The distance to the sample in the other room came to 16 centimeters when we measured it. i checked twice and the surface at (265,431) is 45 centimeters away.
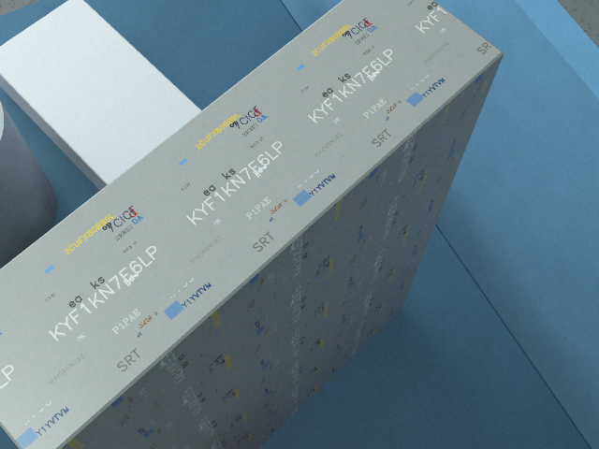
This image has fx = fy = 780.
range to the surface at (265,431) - 45 centimeters
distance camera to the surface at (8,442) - 48 centimeters
